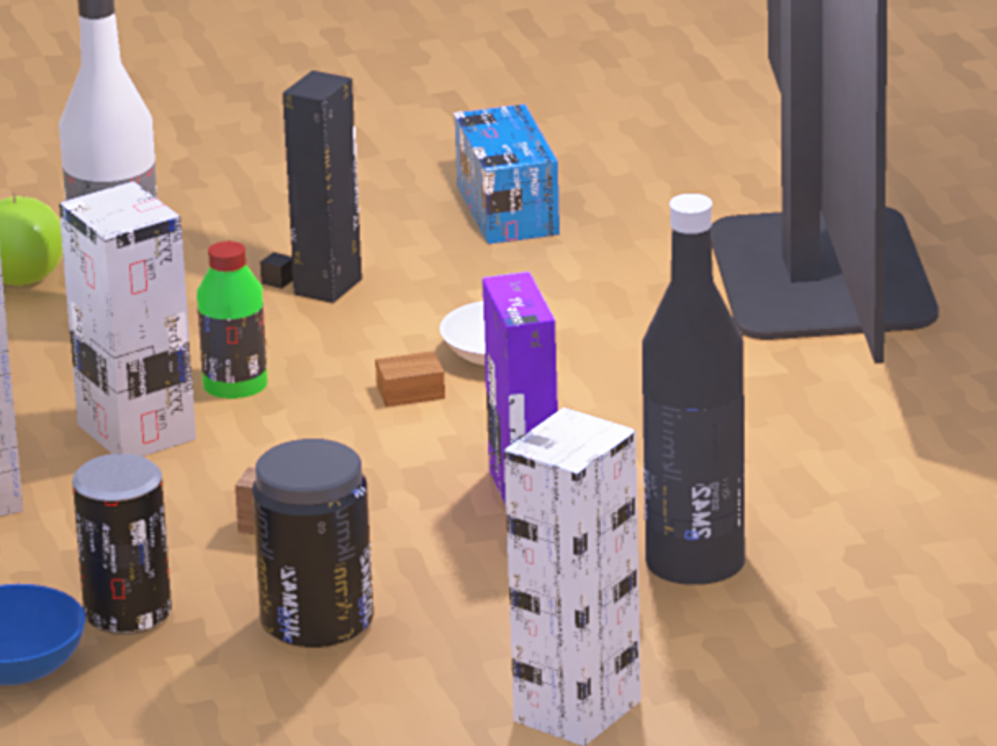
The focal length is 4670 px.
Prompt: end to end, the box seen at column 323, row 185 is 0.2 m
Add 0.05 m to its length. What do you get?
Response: It works out to 0.25 m.

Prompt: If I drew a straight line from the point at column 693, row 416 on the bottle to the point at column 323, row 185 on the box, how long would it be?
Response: 0.57 m

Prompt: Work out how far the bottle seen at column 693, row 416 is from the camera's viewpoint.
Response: That's 3.49 m.

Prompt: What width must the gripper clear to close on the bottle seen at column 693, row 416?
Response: 0.08 m wide.

